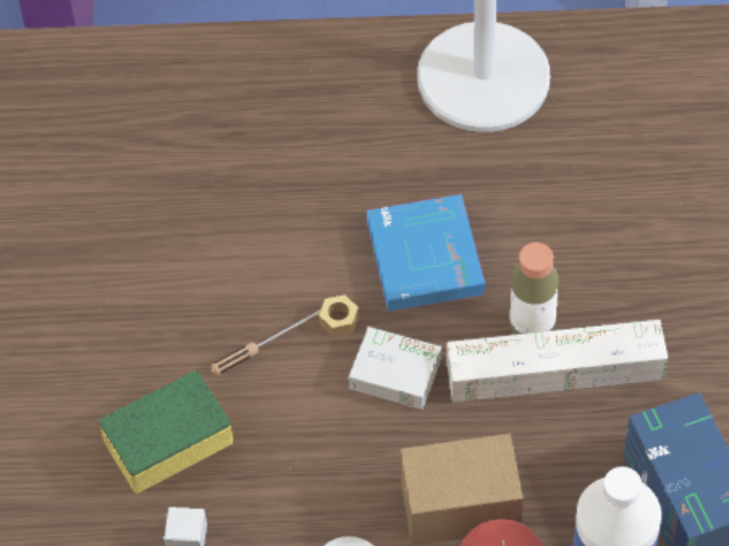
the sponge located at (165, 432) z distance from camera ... 2.13 m.
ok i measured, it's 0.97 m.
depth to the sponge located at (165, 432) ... 0.97 m.
